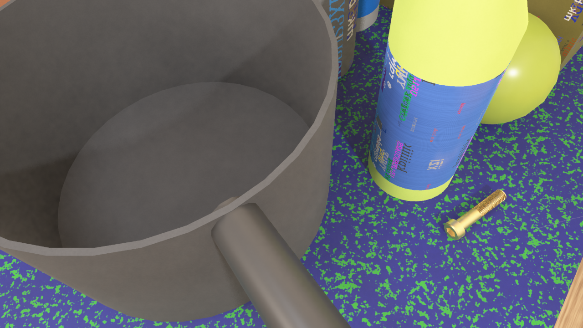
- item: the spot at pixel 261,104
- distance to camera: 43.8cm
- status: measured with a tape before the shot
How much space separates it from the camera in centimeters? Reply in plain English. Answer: 43.8cm from the camera.
